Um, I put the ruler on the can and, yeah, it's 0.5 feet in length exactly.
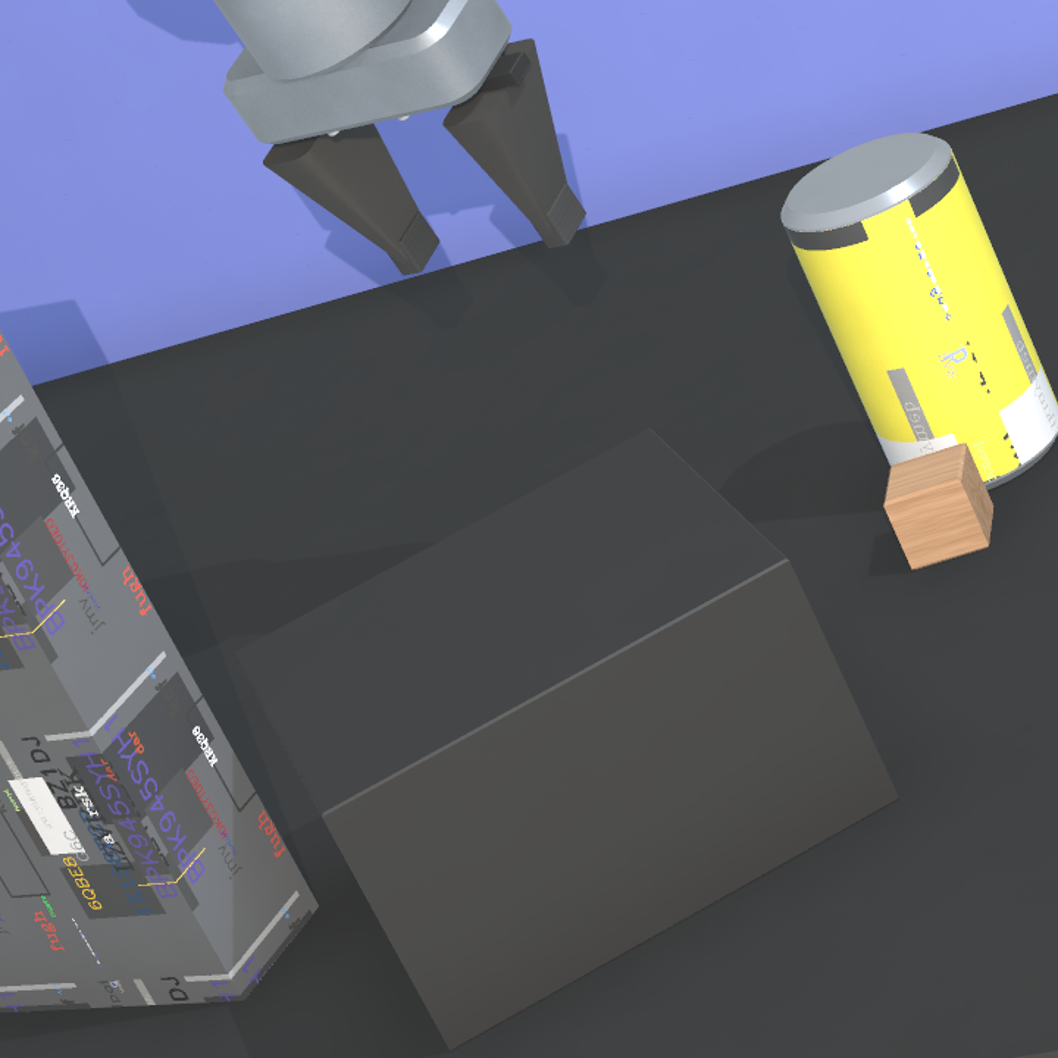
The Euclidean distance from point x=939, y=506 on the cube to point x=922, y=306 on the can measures 0.3 feet.
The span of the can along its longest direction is 0.5 feet.
